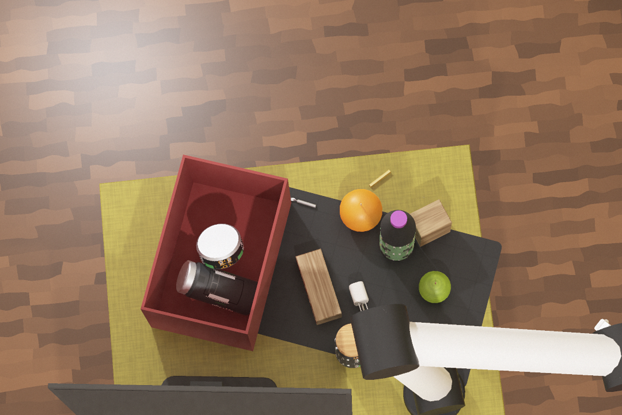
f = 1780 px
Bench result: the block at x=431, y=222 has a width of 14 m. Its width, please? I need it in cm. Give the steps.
14 m can't be right, so I'll go by the picture.
Depth ~ 335.4 cm
Edge pixels: (416, 229), (447, 214)
Size in the image = sqrt((447 - 416)**2 + (229 - 214)**2) = 34 px
Real size = depth * size in the image / focal length = 335.4 * 34 / 1780 = 6.4 cm
